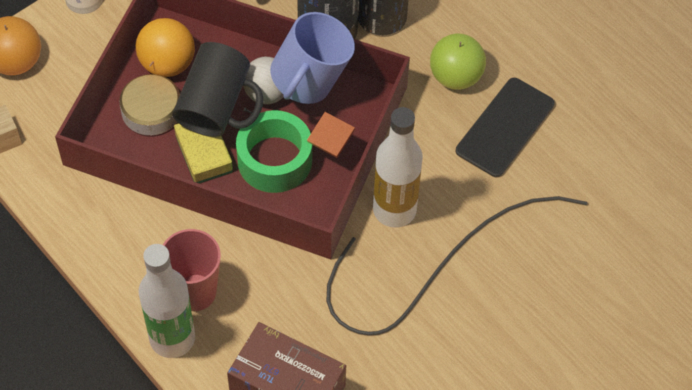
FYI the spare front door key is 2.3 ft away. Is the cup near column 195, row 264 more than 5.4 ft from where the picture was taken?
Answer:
yes
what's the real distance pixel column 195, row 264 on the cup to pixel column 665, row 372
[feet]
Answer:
2.1 ft
